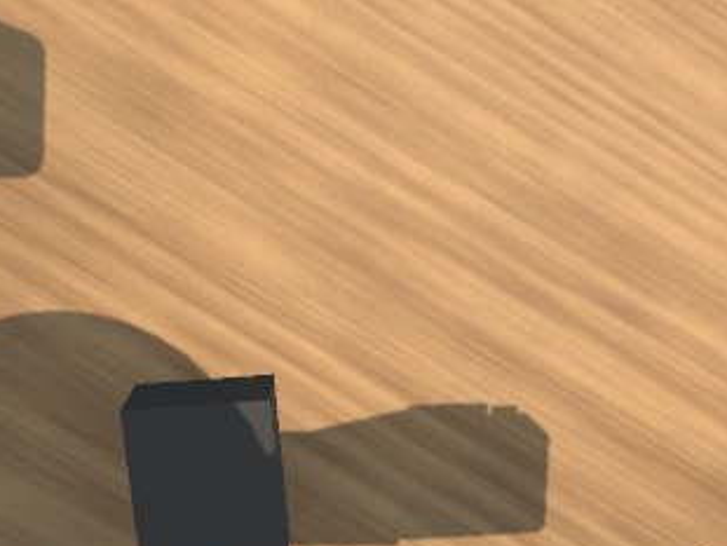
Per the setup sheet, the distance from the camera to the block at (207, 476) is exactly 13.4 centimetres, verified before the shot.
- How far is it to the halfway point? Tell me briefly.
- That would be 6.7 centimetres.
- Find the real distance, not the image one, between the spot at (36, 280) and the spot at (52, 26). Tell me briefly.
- The 3D distance between the spot at (36, 280) and the spot at (52, 26) comes to 3.9 centimetres.
